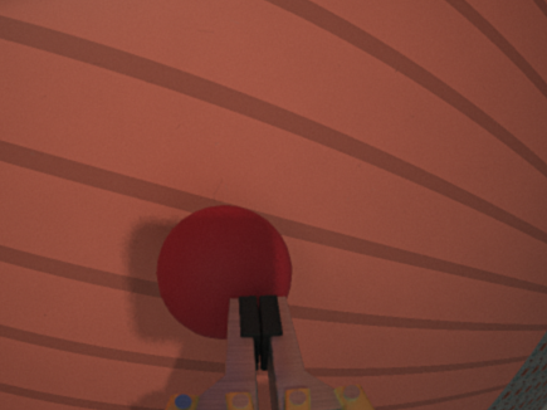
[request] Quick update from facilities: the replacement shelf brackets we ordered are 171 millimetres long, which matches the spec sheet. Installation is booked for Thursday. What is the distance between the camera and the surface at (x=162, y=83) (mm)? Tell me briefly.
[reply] About 150 millimetres from the camera.
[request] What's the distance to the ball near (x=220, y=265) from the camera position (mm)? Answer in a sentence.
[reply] That's 136 millimetres.
